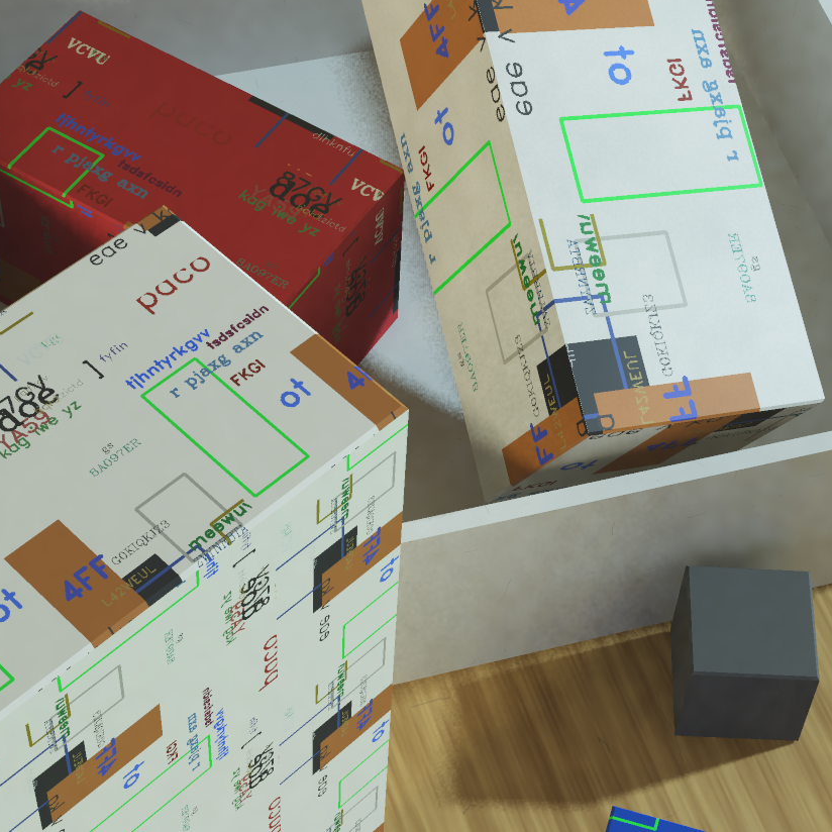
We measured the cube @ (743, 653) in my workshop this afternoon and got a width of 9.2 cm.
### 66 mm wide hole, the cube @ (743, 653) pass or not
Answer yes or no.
no

